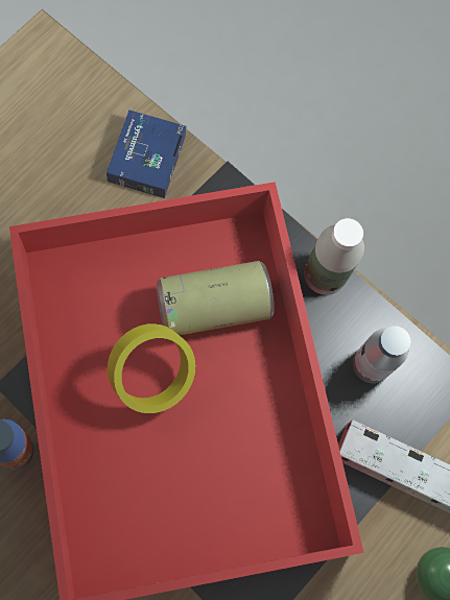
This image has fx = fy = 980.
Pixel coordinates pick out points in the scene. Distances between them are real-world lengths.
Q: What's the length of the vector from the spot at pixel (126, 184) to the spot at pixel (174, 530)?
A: 0.396m
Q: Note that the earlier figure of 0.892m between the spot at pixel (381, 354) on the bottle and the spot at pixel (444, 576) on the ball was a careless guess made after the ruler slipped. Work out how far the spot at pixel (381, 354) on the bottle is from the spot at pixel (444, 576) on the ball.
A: 0.226m
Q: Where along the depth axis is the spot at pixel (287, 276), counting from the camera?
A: 1.077m
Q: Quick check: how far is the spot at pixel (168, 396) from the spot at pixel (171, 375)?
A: 0.038m
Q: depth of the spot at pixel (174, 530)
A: 1.058m
